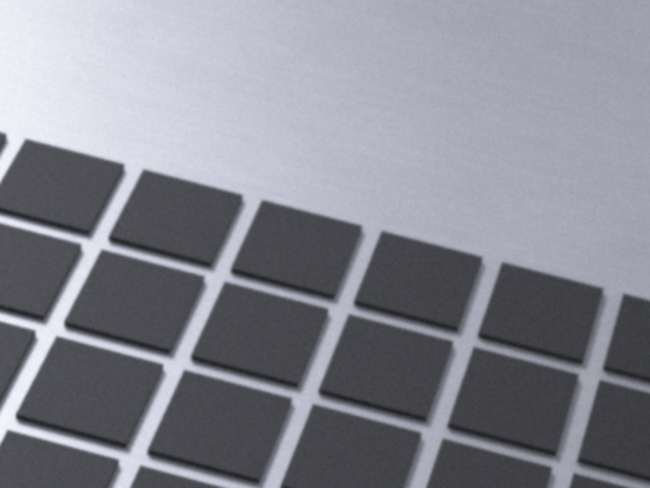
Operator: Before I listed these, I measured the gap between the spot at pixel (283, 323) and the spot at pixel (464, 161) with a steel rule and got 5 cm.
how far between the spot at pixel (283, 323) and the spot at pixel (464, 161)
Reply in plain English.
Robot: It comes to 5 cm.
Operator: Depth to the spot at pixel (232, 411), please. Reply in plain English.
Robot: The camera is 36.3 cm from the spot at pixel (232, 411).
